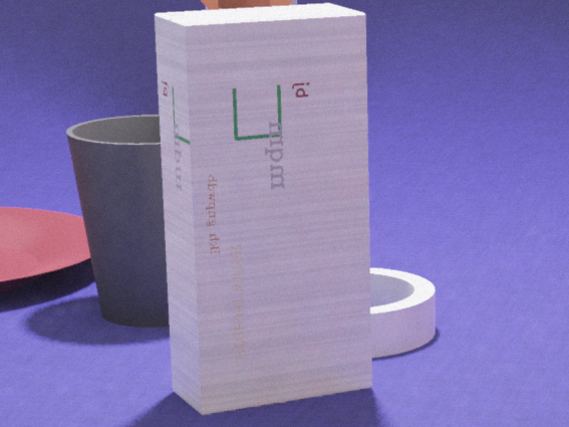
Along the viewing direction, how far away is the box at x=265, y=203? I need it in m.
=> Approx. 0.903m.
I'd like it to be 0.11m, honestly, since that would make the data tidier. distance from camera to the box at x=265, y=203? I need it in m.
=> Approx. 0.903m.
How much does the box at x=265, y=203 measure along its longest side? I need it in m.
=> Approx. 0.188m.
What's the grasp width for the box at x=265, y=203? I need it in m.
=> Approx. 0.097m.
